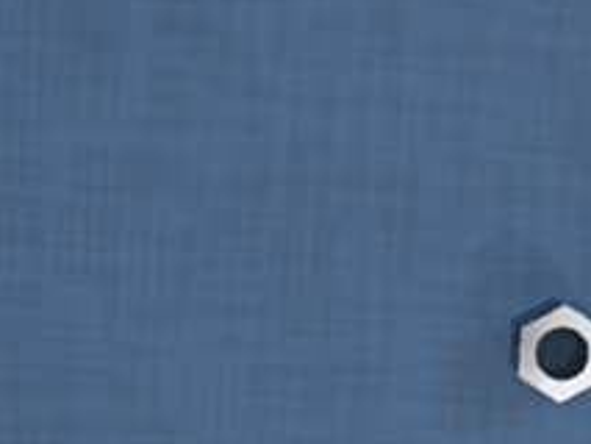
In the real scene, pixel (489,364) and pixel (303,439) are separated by 1.9 inches, point to point.
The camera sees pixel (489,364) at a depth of 6.4 inches.
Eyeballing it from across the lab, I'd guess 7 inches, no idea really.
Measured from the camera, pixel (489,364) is 6.4 inches away.
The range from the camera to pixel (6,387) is 6.8 inches.
